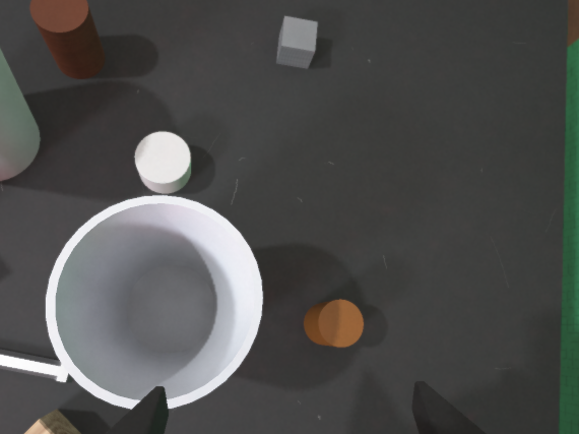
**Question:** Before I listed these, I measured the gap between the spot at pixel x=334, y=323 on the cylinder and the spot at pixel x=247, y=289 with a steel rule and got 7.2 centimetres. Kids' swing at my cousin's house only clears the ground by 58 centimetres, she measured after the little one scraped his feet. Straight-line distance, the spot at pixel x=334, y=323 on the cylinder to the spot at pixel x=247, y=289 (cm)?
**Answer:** 7.2 centimetres

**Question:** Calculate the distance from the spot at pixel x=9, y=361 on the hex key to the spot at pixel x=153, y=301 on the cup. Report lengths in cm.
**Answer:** about 7.3 centimetres

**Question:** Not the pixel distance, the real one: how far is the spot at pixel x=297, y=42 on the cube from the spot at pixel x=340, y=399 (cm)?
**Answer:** about 20.5 centimetres

